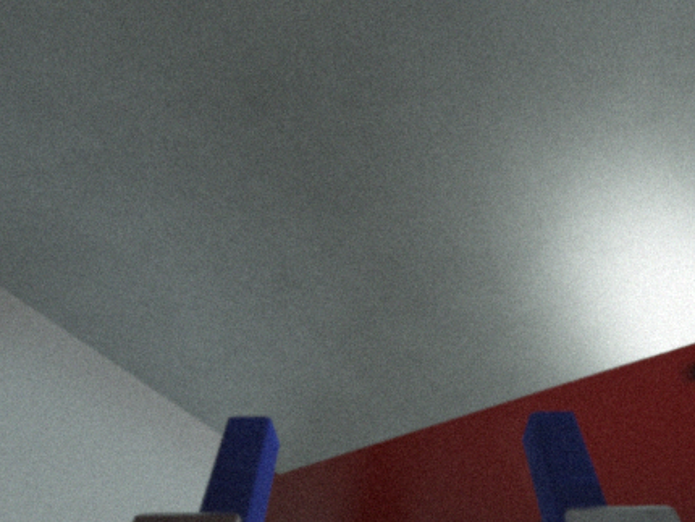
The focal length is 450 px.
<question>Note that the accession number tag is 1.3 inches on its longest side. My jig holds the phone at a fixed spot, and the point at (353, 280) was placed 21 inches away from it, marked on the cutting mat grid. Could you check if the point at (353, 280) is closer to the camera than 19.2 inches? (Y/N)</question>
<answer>N</answer>
